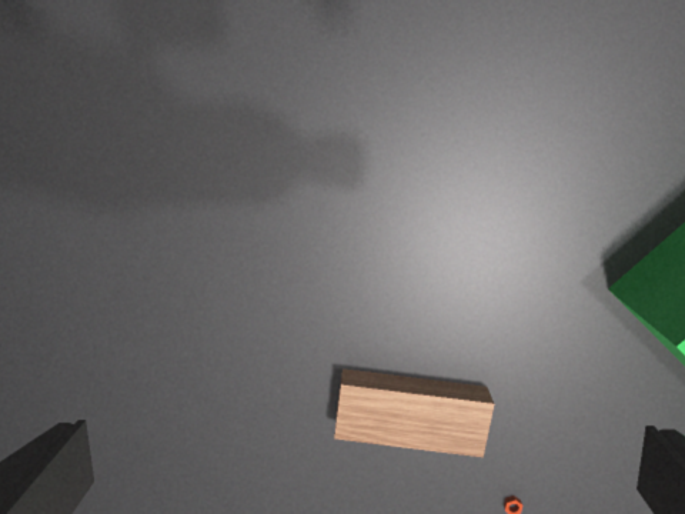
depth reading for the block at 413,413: 324 mm.
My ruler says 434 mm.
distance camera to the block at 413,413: 434 mm.
